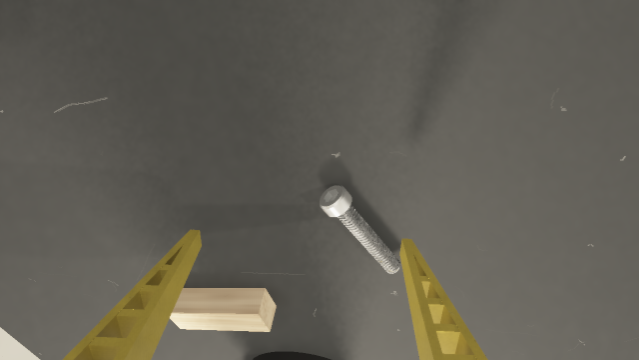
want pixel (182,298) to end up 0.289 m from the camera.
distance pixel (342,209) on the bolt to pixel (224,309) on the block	0.113 m
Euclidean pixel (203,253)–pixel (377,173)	0.112 m
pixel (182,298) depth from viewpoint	0.249 m
